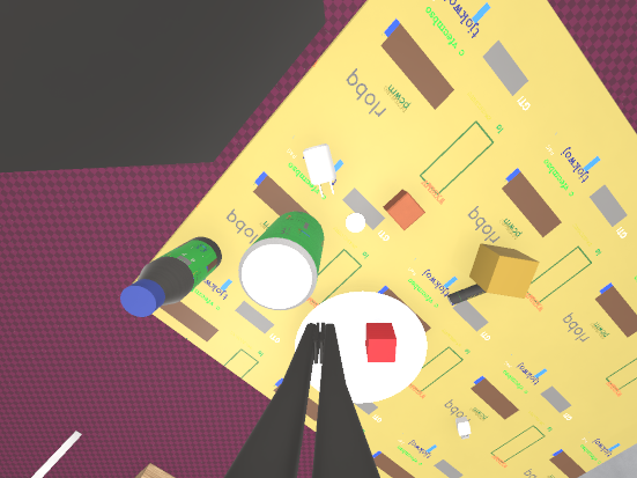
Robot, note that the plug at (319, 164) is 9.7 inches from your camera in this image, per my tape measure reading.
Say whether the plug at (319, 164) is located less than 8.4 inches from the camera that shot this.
no

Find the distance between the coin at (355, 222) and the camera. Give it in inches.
11

